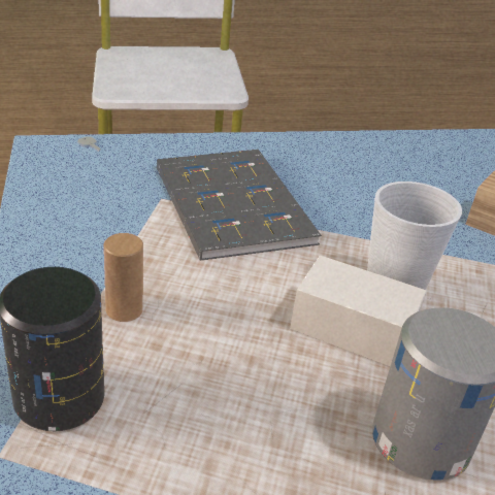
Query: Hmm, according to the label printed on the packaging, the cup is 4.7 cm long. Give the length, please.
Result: 4.7 cm
